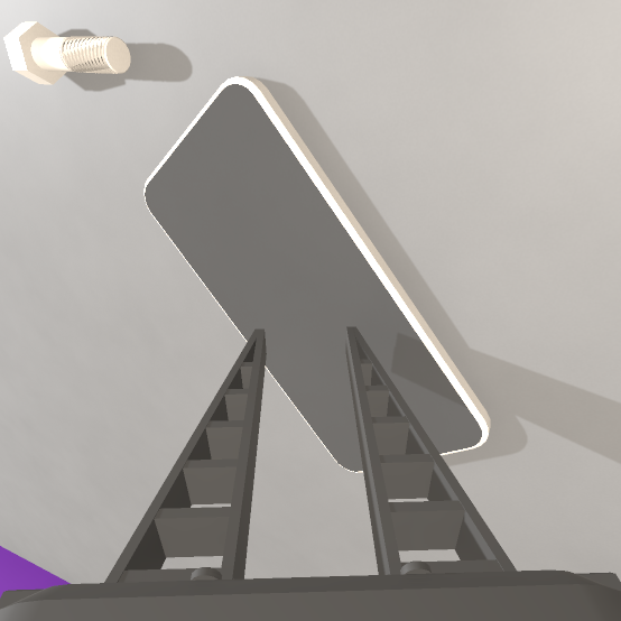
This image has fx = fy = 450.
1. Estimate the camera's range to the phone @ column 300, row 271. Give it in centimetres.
16.8 cm
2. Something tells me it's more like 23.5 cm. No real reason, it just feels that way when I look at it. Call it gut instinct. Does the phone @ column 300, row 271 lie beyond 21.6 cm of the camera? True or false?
False
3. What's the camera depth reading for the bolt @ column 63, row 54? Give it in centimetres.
16.6 cm
